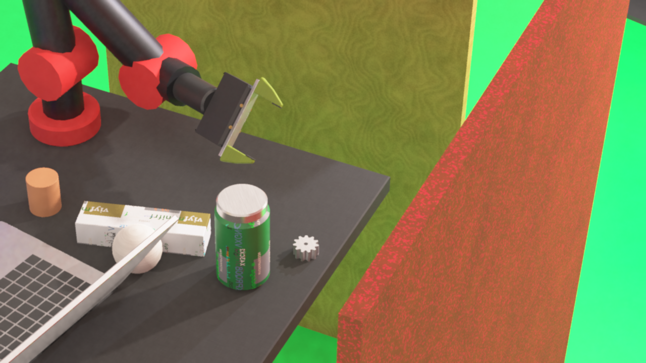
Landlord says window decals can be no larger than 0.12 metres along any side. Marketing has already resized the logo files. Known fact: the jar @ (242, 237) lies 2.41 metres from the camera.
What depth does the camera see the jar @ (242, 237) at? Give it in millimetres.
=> 2410
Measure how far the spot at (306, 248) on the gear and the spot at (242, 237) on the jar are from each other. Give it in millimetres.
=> 175
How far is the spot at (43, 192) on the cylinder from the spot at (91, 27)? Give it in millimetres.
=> 323
